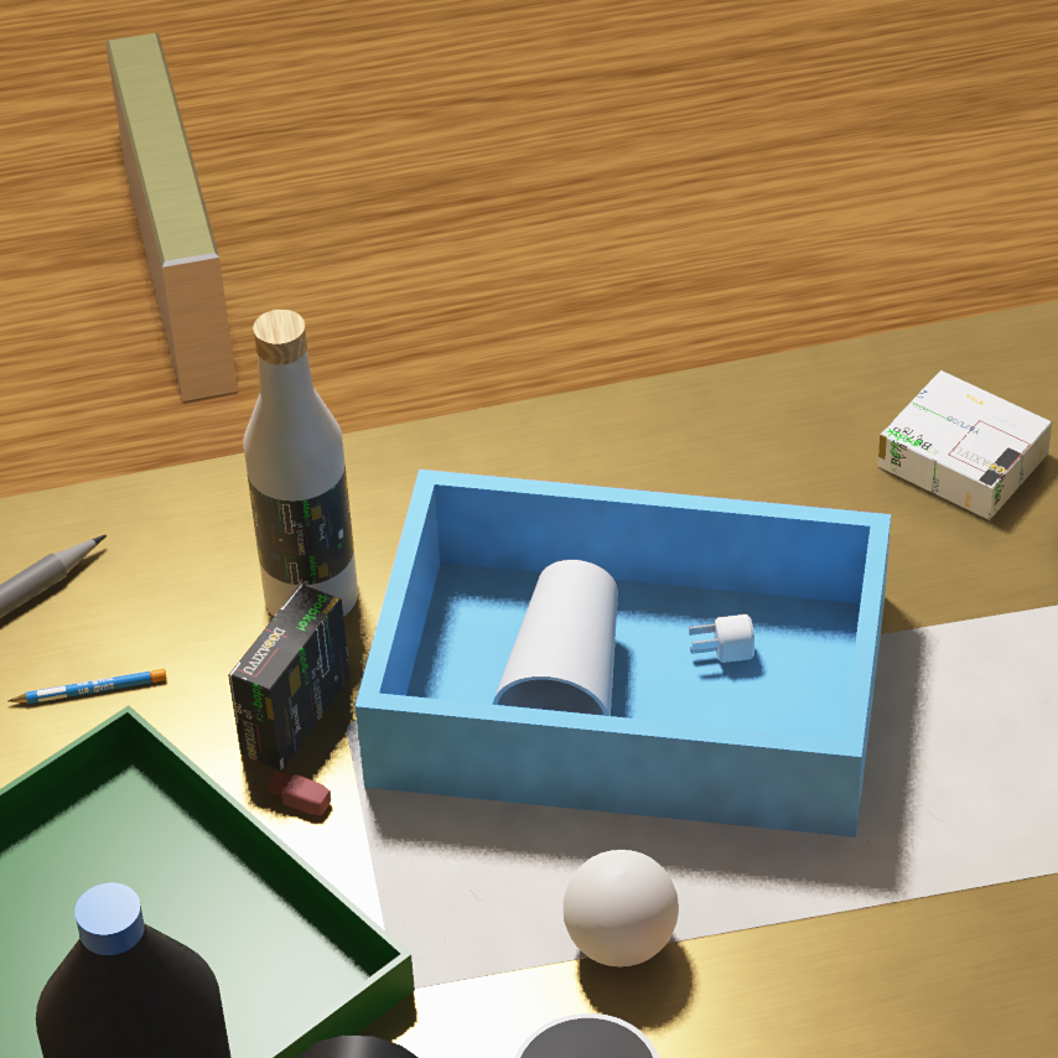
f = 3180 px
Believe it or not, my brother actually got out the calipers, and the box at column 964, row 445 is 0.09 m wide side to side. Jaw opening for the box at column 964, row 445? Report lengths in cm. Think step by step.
Actual size ≈ 9.0 cm (your figure)
There's nothing to calculate: the width is 9.0 cm.
